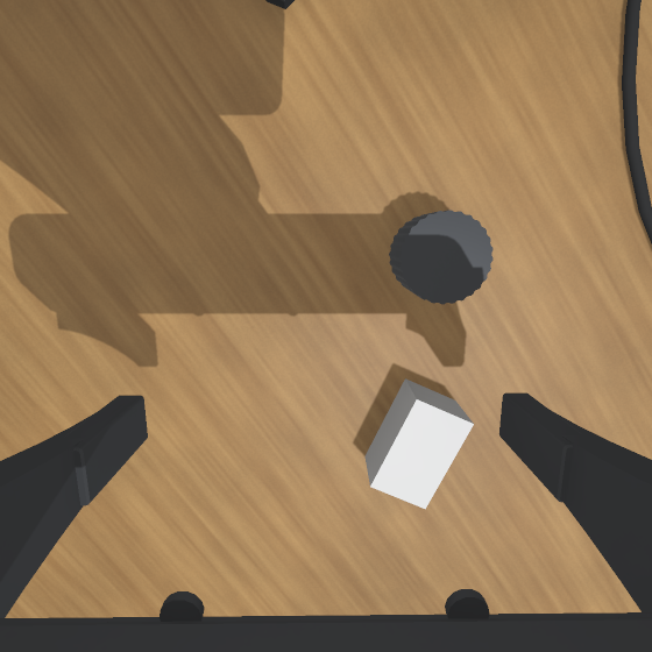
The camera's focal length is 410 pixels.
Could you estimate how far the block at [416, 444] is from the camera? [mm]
~146 millimetres
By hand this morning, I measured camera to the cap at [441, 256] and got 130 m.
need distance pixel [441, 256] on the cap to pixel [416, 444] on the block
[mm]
~66 millimetres
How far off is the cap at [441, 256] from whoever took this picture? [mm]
About 130 millimetres, going by the photo. Is 130 m a typo?
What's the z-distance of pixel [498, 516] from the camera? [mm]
~176 millimetres
